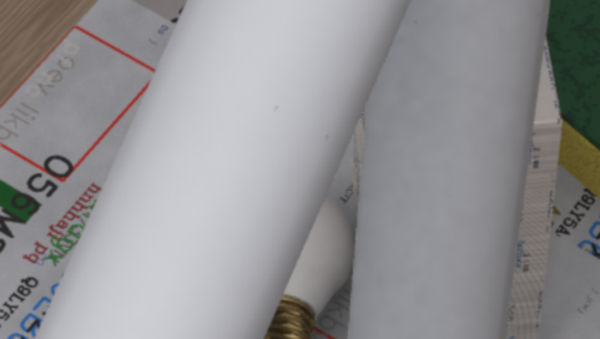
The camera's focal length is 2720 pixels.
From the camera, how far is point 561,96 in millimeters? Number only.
1107

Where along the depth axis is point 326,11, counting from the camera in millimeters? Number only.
576

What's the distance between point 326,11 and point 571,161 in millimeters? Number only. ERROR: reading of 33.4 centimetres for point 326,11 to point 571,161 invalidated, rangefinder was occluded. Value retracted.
558

